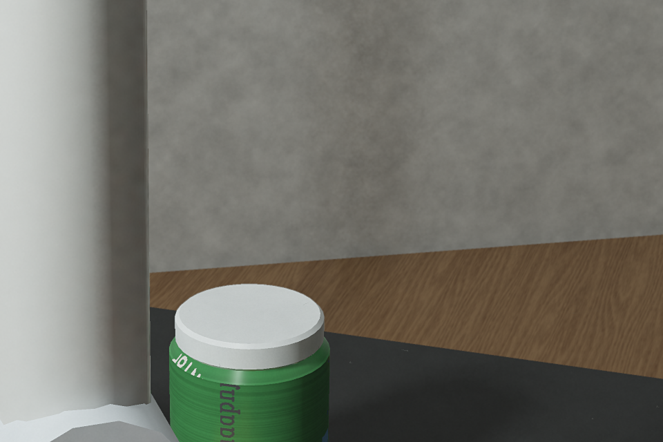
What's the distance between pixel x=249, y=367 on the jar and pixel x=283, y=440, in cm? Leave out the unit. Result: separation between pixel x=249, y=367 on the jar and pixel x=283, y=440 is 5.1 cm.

5.1

